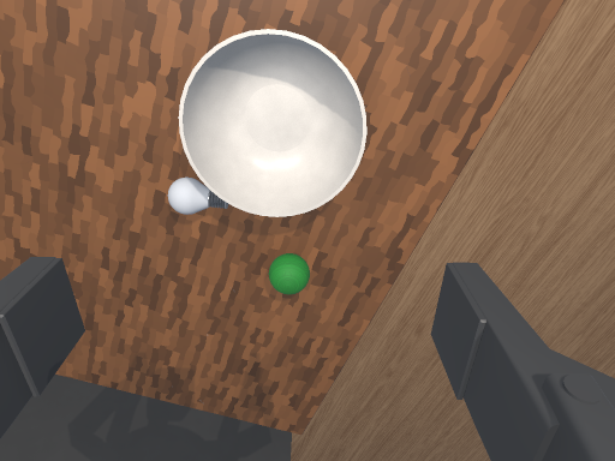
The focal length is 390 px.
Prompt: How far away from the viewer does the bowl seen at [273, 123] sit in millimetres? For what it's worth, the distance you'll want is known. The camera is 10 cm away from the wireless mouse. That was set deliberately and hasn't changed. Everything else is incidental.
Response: 350 mm

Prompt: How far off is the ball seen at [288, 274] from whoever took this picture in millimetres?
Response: 388 mm

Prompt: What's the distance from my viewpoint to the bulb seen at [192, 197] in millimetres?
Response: 358 mm

